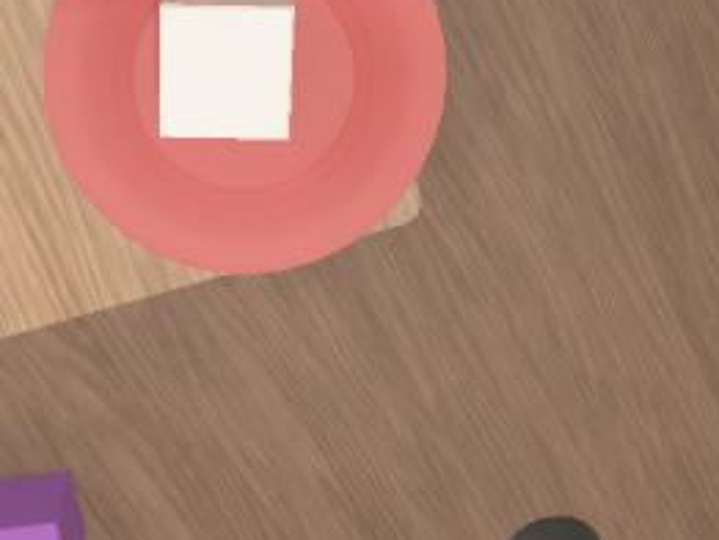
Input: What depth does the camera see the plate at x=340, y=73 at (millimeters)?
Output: It's 444 millimetres away.
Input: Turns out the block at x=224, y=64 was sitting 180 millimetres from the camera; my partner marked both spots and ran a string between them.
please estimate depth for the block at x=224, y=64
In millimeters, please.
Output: Depth: 180 millimetres.
